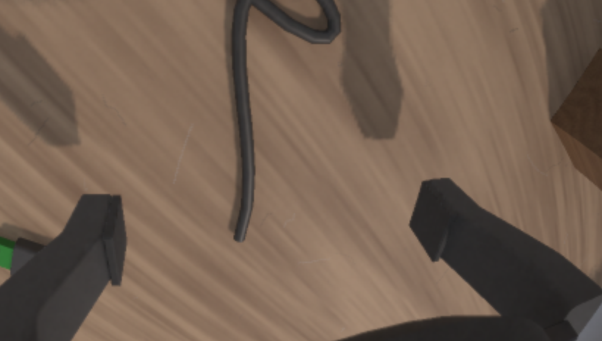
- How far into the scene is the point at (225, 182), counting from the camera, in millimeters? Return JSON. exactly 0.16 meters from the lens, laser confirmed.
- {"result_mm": 160}
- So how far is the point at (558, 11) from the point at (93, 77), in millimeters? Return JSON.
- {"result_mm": 198}
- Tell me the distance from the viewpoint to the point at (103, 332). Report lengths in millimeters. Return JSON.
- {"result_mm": 192}
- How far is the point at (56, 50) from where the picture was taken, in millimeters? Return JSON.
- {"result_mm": 117}
